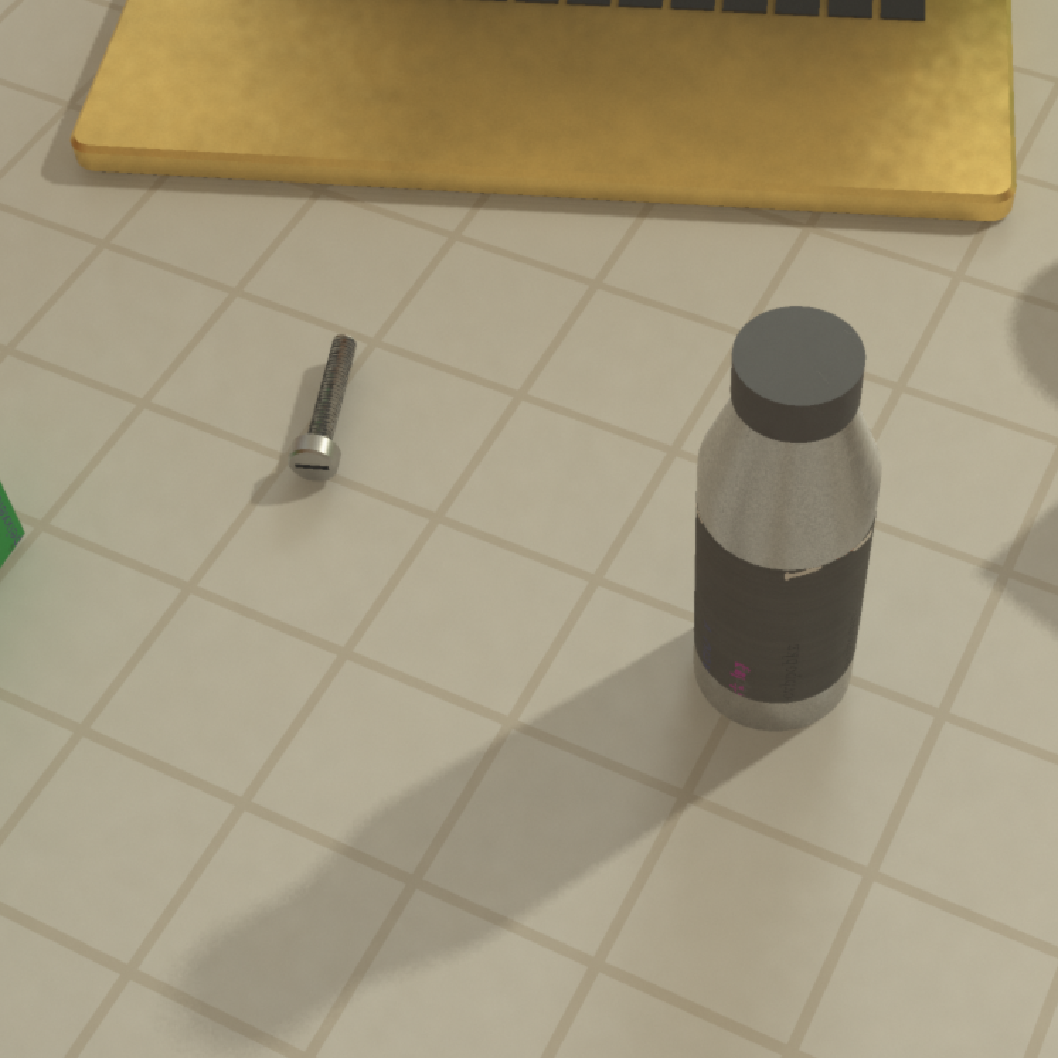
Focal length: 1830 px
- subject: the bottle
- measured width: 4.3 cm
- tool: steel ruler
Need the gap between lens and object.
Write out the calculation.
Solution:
Physical span = 4.3 cm (given)
Endpoints: (695, 515), (873, 521)
Span in the image = √((873 − 695)² + (521 − 515)²) = 178 px
Depth = focal length × physical span / span in the image = 1830 × 4.3 / 178 = 44.2 cm
